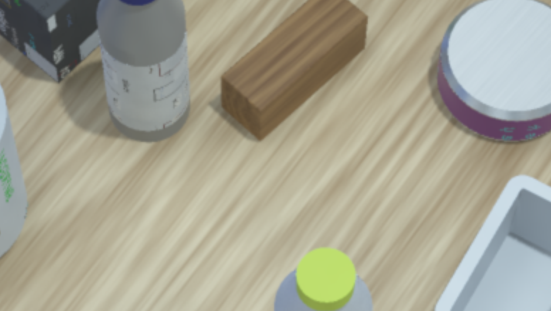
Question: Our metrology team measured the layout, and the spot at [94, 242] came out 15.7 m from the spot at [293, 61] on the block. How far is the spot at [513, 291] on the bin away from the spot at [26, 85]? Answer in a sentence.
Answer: I get 31.7 cm.

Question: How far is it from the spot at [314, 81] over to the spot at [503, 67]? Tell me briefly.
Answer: Close to 11.2 cm.

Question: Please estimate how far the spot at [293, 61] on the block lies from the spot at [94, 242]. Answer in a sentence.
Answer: About 15.7 cm, going by the photo. Is 15.7 m a typo?

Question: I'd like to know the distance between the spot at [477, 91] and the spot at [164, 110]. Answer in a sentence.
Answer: That's roughly 18.3 cm.

